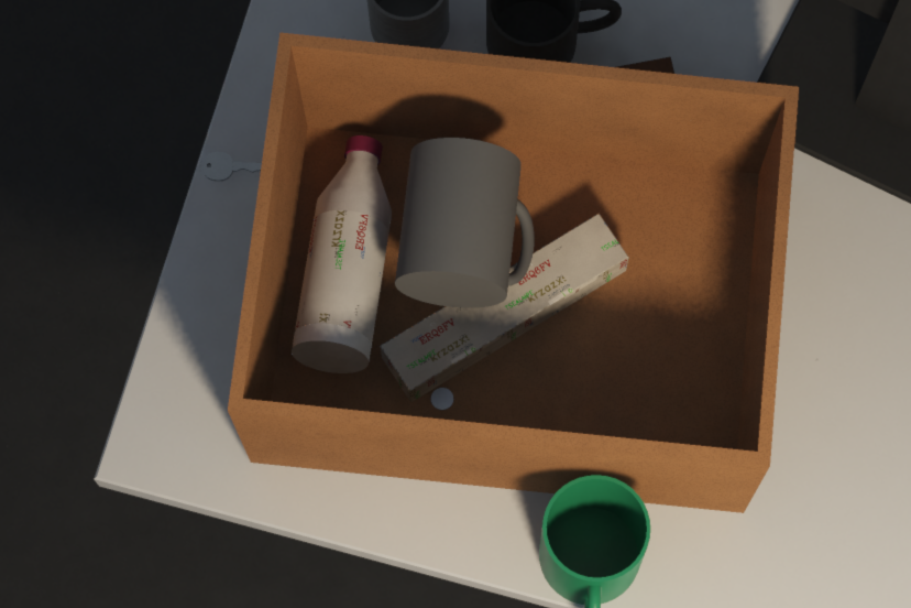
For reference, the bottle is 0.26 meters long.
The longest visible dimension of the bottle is 0.26 meters.
